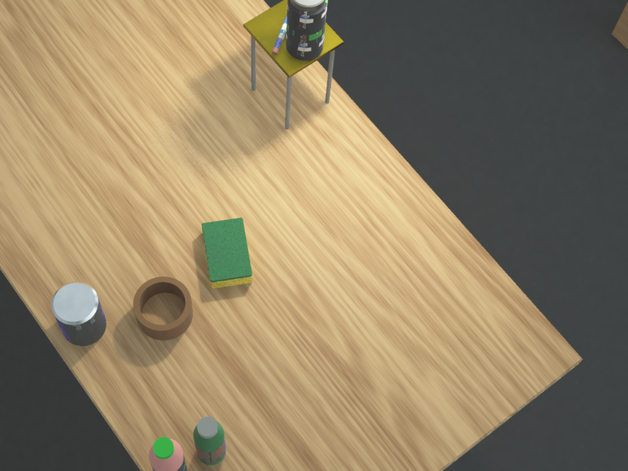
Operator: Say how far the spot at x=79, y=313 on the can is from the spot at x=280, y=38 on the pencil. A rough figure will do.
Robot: 2 feet or so.
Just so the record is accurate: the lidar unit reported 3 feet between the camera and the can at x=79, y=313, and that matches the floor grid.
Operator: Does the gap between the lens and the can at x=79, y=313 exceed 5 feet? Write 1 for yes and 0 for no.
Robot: 0
